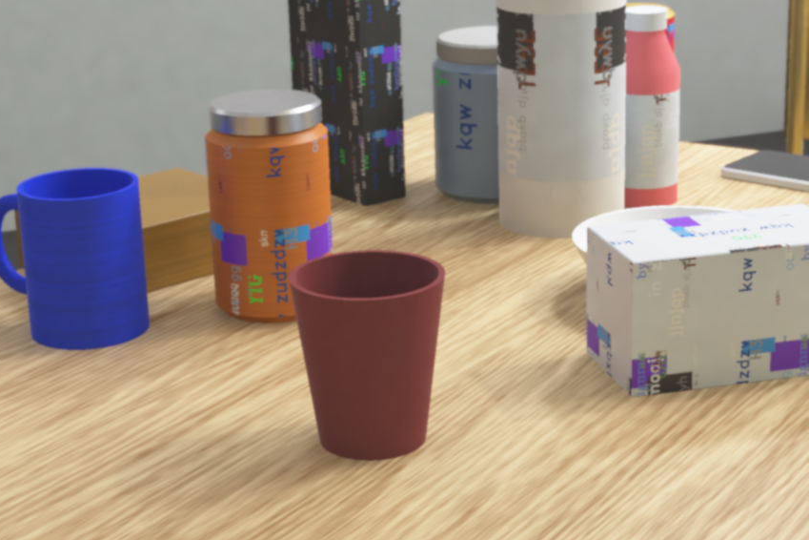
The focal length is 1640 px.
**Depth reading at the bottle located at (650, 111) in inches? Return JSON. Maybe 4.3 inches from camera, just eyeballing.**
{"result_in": 46}

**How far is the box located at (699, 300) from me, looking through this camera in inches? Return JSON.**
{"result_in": 33.6}

